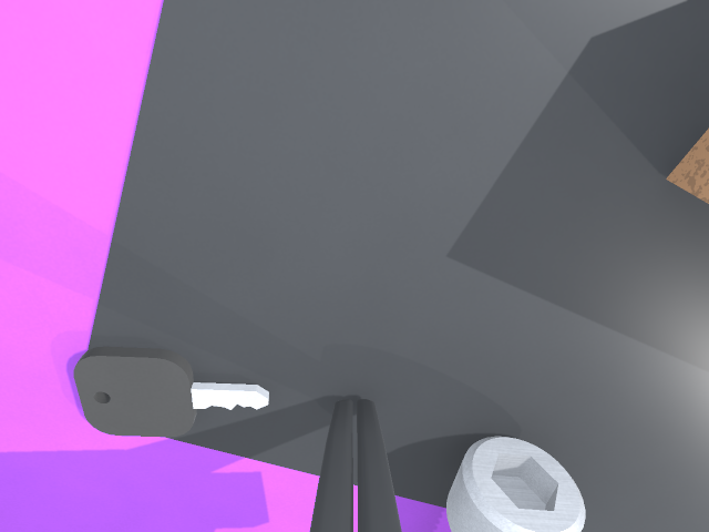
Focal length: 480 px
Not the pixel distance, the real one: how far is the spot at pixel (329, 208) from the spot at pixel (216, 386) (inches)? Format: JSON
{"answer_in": 2.2}
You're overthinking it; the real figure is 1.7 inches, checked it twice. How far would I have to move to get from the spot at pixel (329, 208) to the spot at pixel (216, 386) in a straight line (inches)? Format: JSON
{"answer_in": 1.7}
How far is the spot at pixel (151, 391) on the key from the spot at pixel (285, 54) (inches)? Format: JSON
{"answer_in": 2.6}
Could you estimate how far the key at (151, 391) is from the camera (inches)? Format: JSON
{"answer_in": 3.6}
